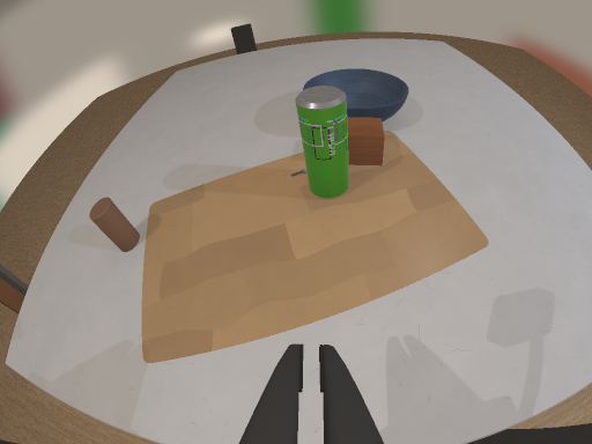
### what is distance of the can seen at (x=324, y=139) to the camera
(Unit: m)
Approximately 0.268 metres

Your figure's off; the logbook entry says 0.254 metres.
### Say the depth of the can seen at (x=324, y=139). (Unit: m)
0.254 metres

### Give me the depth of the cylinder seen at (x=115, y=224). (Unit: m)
Approximately 0.285 metres

